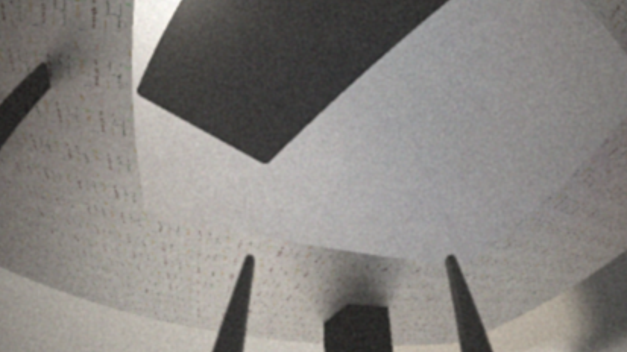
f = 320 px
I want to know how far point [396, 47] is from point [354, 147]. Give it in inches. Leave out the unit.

7.3

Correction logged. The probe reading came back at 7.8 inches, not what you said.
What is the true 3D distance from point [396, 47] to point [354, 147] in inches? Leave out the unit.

7.8

